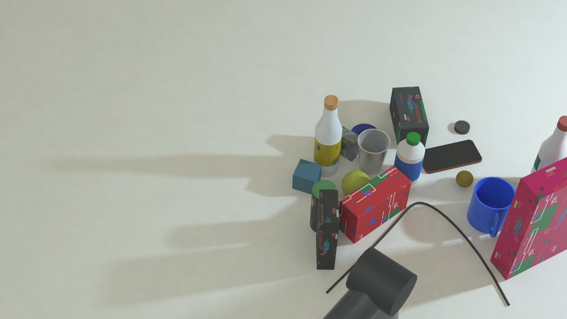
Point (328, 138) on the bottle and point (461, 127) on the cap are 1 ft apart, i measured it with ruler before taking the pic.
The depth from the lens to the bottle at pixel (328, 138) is 4.9 ft.
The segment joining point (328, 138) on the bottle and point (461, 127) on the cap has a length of 1 ft.
